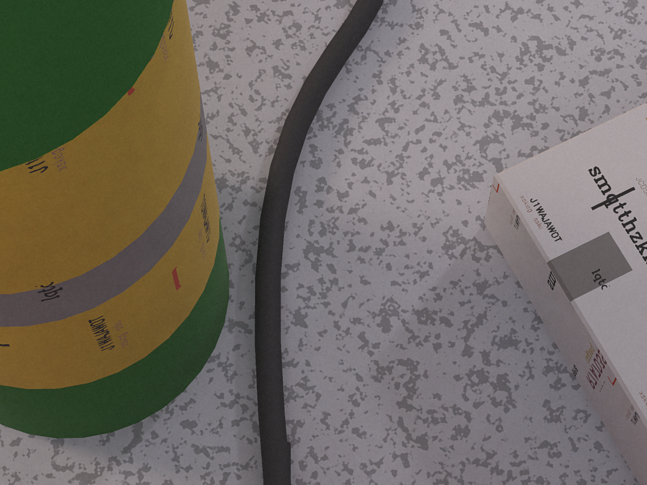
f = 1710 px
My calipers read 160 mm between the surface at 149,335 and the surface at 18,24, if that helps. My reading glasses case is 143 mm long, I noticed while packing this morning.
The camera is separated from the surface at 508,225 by 472 mm.
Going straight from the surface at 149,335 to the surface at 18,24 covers 160 mm.
